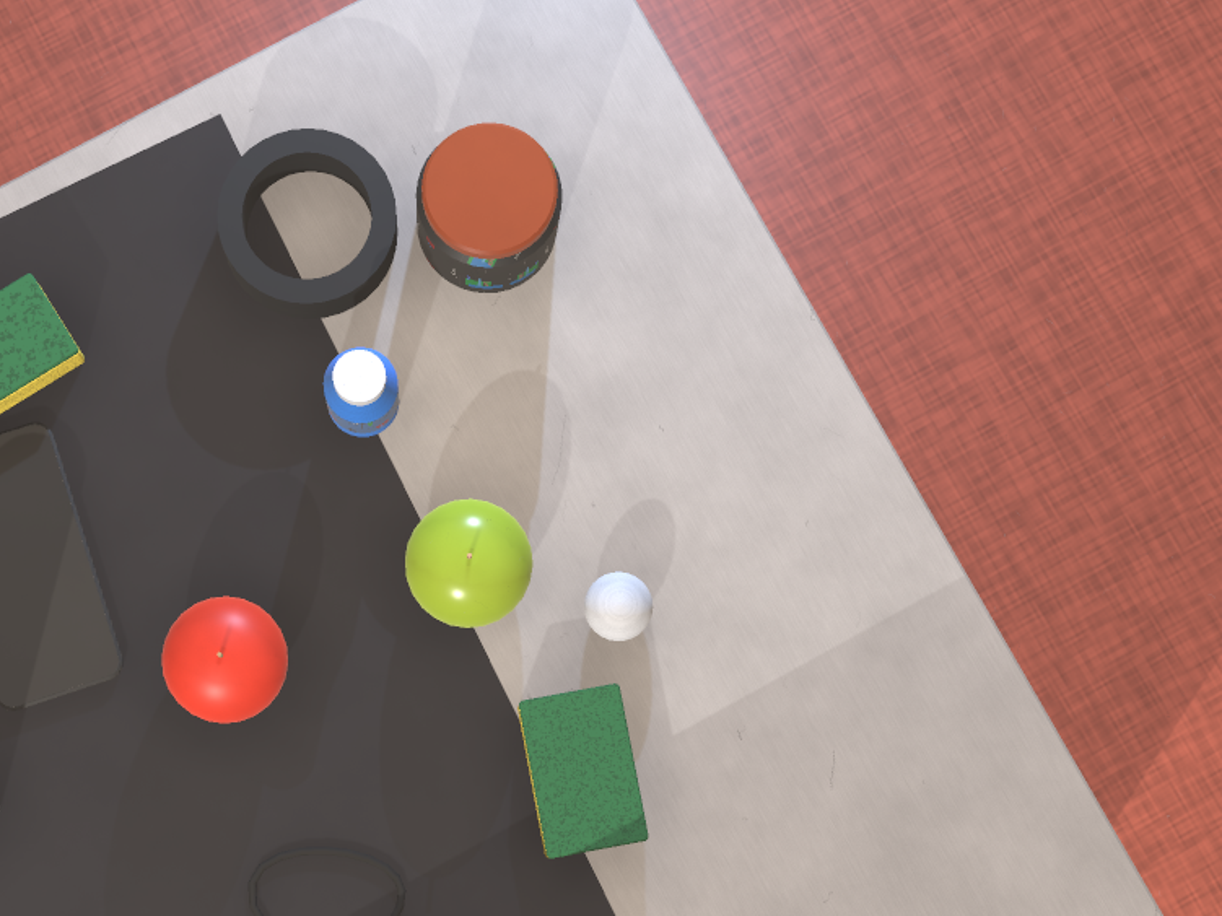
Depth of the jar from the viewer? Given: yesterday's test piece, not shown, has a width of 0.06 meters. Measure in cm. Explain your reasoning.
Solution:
Actual span ~ 8.1 cm
Endpoints: (417, 207), (560, 207)
Span in the image = 560 - 417 = 143 px
Focal length ~ 2920 px
Depth = focal length * actual span / span in the image = 2920 * 8.1 / 143 = 165.4 cm
